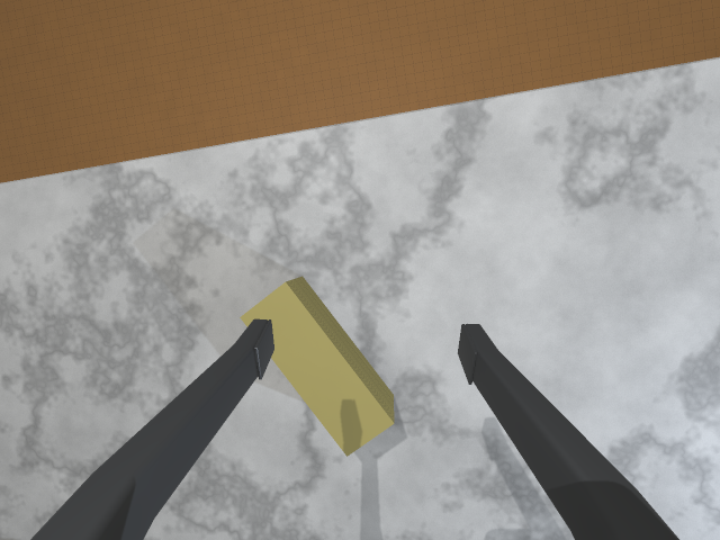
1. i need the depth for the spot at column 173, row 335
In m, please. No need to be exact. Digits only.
0.34
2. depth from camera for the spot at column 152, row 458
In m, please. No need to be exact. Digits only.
0.09
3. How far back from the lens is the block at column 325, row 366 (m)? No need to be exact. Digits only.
0.27
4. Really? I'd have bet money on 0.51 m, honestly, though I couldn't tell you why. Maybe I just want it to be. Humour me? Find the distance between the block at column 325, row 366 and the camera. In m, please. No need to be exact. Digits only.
0.27
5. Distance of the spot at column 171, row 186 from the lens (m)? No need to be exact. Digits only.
0.33
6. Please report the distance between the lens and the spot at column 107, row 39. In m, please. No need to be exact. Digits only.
1.12
